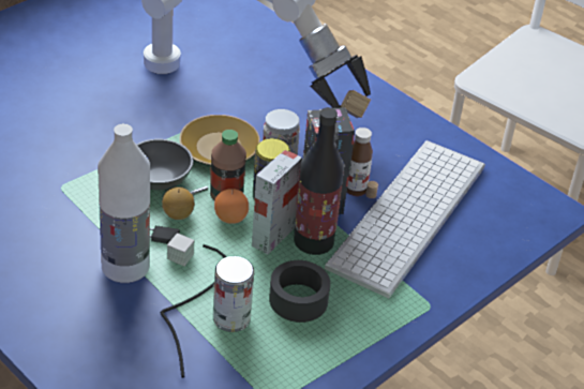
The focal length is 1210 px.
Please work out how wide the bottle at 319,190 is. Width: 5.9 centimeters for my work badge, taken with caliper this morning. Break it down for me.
Depth ≈ 212.1 cm
Edge pixels: (300, 178), (341, 183)
Size in the image = √((341 - 300)² + (183 - 178)²) = 41 px
True size = depth · size in the image / focal length = 212.1 · 41 / 1210 = 7.2 cm
